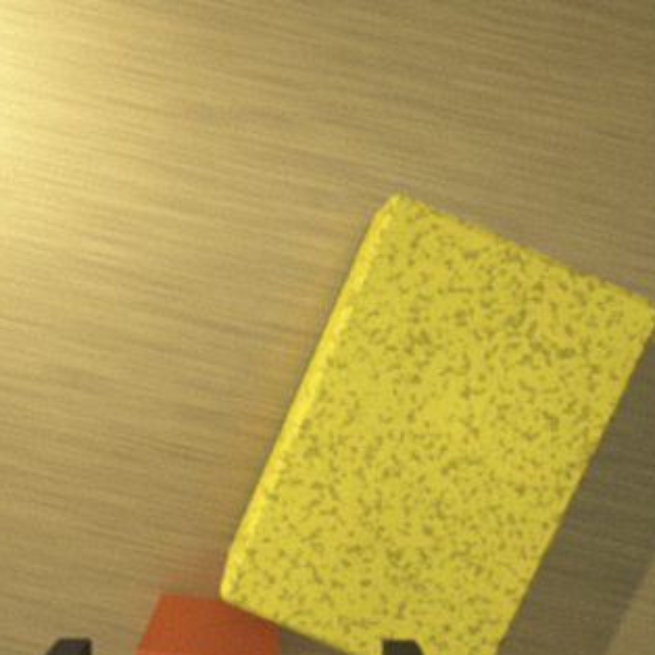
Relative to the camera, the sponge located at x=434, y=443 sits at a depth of 6.2 in.
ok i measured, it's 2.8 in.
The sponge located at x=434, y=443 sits 2.8 in from the camera.
